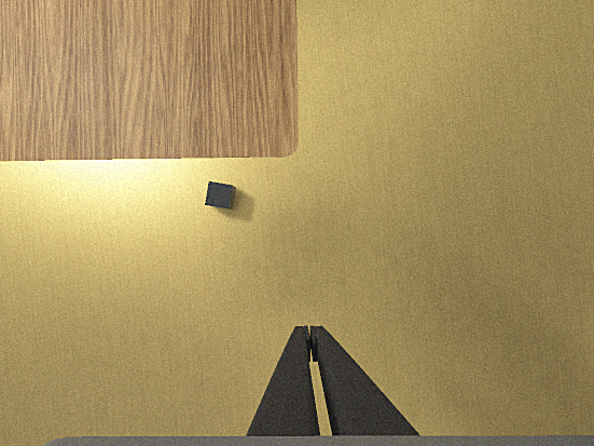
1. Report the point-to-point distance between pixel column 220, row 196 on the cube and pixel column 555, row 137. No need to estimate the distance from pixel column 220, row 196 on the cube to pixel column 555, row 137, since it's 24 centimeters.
24 centimeters.
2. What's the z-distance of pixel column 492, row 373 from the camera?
23 centimeters.
